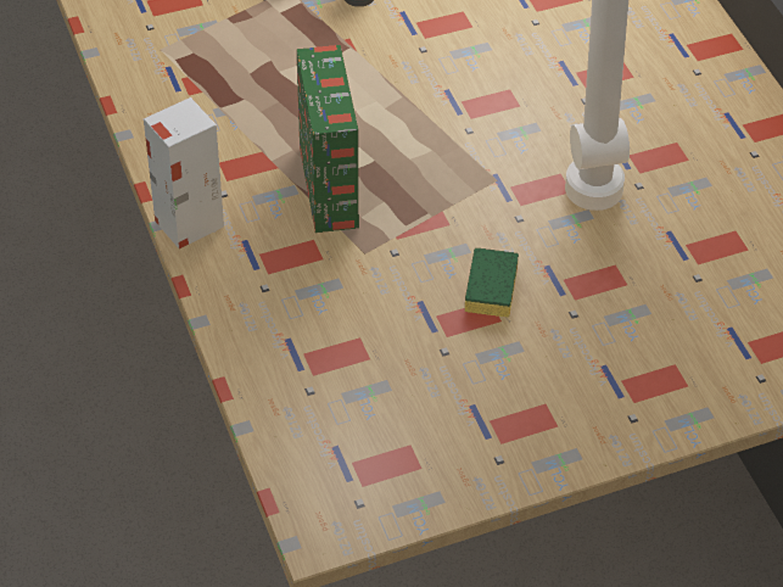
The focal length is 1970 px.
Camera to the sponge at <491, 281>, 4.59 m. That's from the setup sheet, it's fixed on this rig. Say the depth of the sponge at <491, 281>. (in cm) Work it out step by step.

Depth: about 459.0 cm (from the question)
Answer: 459.0 cm
